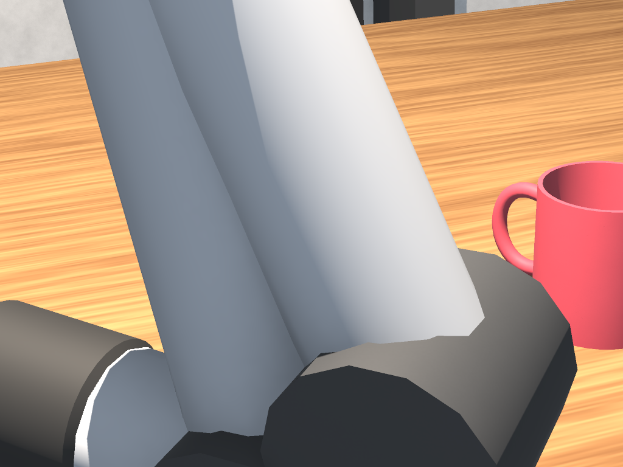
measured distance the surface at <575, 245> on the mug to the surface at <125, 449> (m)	0.363
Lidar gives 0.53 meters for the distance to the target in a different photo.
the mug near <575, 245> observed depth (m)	0.663
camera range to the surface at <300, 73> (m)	0.303
